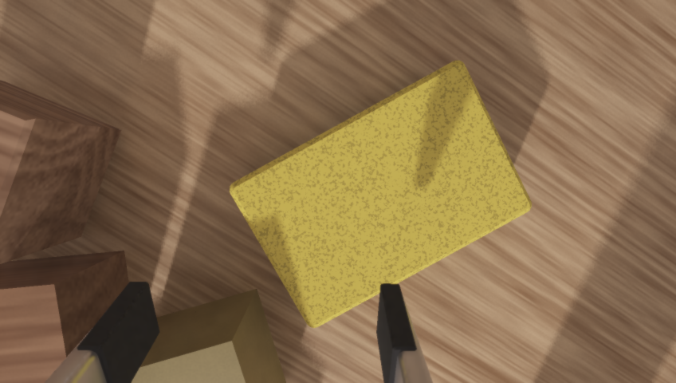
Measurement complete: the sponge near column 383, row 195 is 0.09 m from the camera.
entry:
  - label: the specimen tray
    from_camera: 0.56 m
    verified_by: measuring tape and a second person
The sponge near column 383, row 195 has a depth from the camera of 0.09 m.
